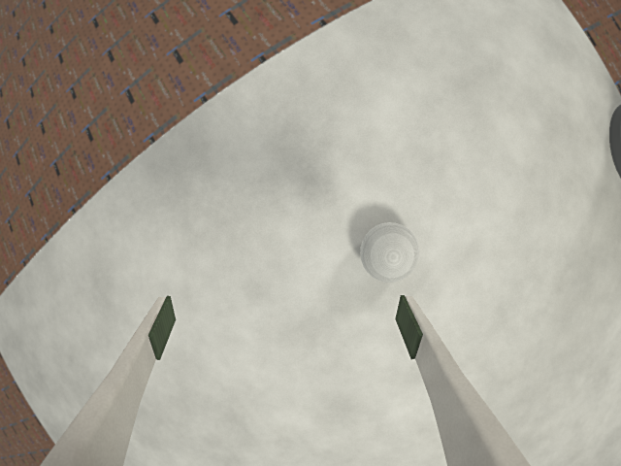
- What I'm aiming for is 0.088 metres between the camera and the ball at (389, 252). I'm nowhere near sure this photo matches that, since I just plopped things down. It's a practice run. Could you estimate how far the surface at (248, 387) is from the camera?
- 0.284 metres
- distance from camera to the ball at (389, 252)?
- 0.217 metres
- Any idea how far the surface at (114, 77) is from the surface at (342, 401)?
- 1.528 metres
